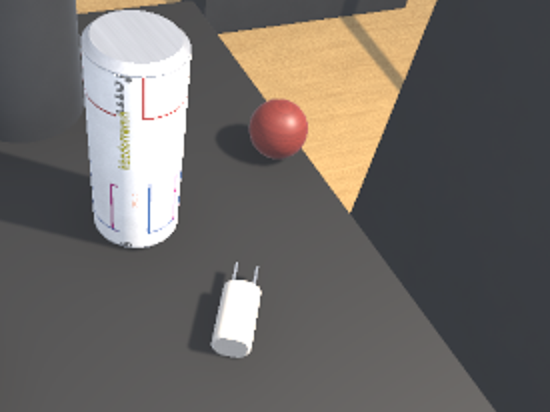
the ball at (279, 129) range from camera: 43.8cm
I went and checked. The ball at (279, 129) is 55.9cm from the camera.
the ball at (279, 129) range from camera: 55.9cm
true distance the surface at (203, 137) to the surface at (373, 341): 25.7cm
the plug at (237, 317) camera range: 43.4cm
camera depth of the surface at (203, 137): 60.2cm
